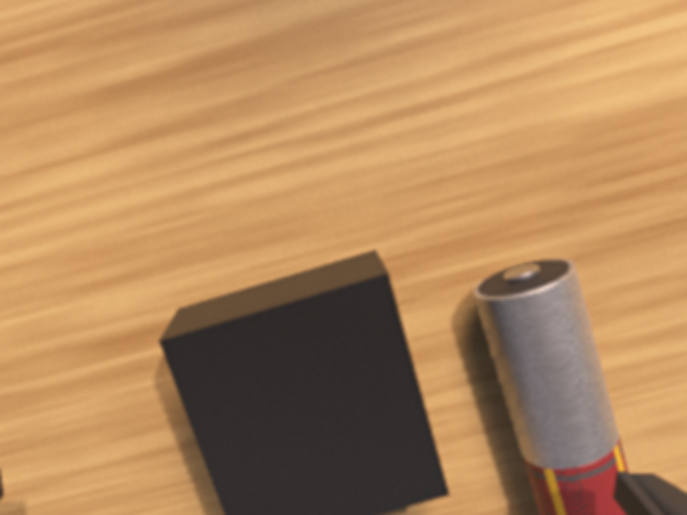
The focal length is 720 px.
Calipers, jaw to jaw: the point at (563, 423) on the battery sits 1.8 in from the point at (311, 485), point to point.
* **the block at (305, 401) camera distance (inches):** 4.7
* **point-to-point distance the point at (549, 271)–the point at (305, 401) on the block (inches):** 1.9
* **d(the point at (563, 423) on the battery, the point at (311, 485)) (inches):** 1.8
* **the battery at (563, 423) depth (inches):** 5
